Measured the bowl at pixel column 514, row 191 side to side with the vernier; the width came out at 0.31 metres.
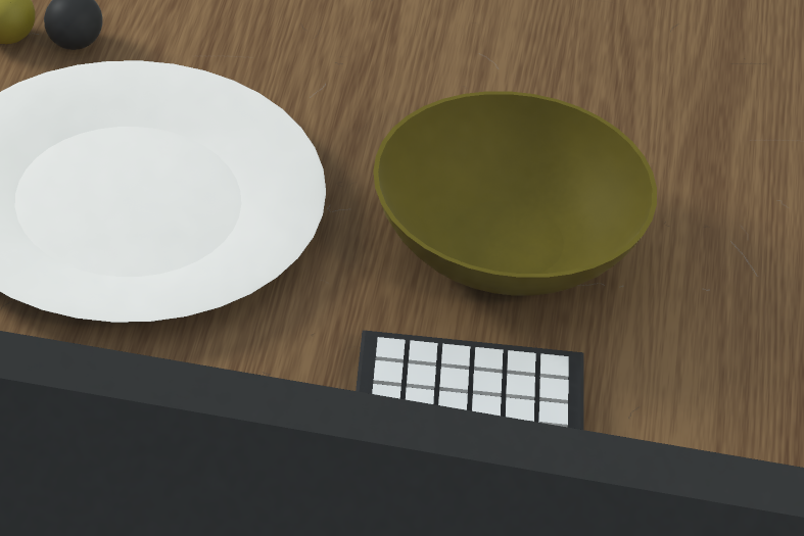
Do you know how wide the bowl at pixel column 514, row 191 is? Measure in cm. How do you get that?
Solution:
True size = 31.0 cm (as stated)
There's nothing to calculate: the width is 31.0 cm.
